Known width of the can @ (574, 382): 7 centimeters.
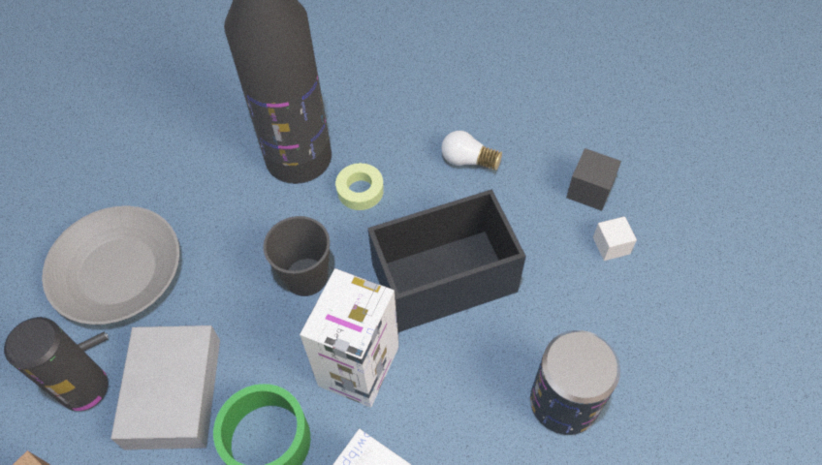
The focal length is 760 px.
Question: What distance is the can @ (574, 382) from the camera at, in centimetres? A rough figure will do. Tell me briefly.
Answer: Depth: 71 centimeters.

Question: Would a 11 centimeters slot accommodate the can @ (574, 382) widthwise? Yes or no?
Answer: yes

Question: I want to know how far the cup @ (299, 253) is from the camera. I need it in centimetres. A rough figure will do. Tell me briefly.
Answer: 90 centimeters.

